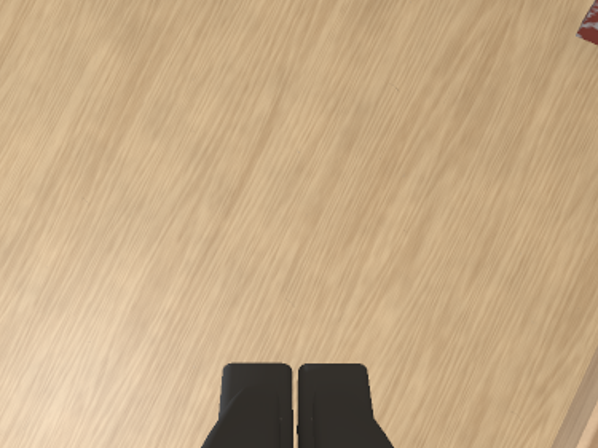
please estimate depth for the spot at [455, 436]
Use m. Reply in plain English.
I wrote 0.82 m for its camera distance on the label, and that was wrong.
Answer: Estimated at 0.937 m.
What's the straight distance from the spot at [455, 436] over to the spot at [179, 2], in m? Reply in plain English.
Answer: Roughly 0.56 m.
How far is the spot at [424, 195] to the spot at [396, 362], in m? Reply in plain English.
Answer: 0.179 m
